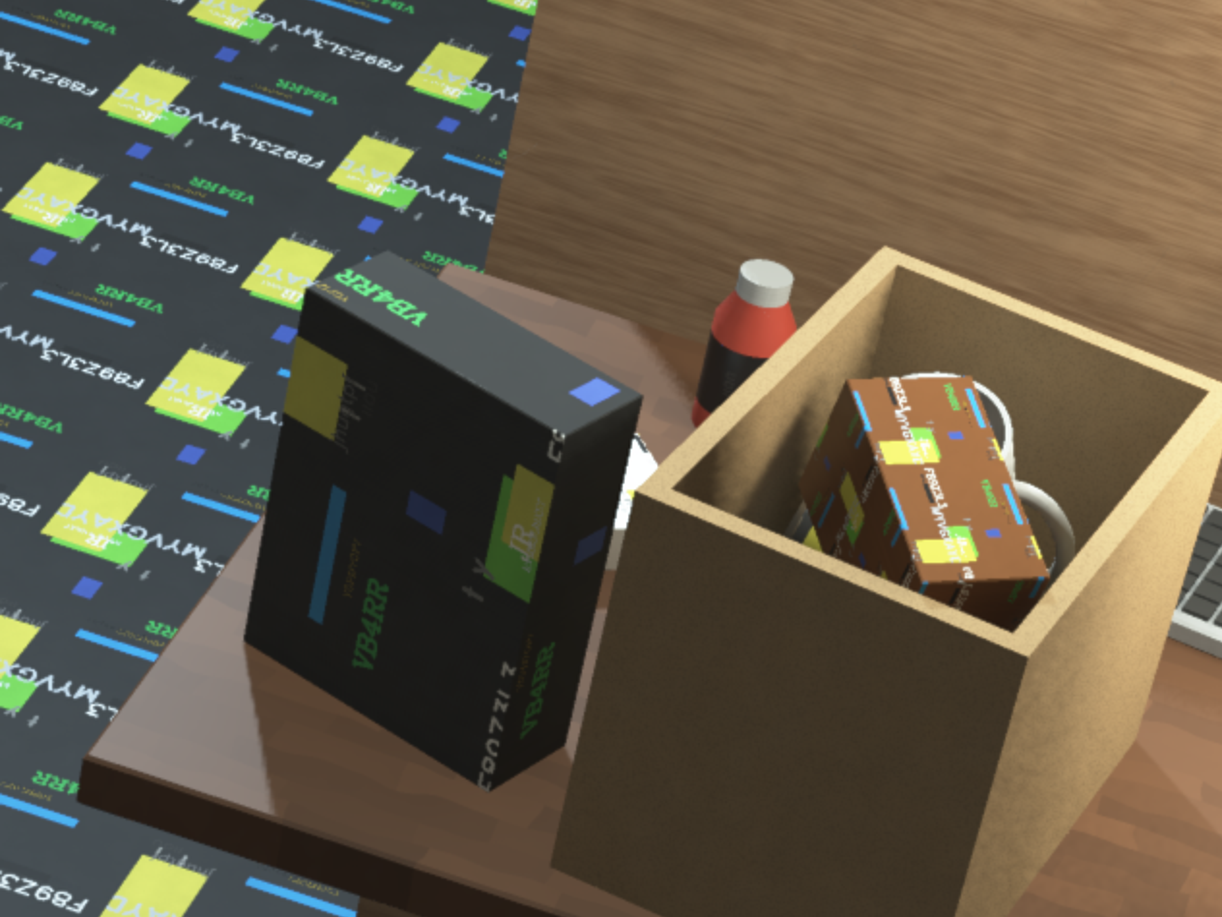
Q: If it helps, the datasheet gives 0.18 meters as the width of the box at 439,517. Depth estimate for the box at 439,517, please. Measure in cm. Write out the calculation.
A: Physical size = 18.0 cm (given)
Edges: (271, 484), (605, 558)
Size in the image = √((605 - 271)² + (558 - 484)²) = 342 px
Focal length ≈ 4620 px
Depth = focal length · physical size / size in the image = 4620 · 18.0 / 342 = 243.2 cm
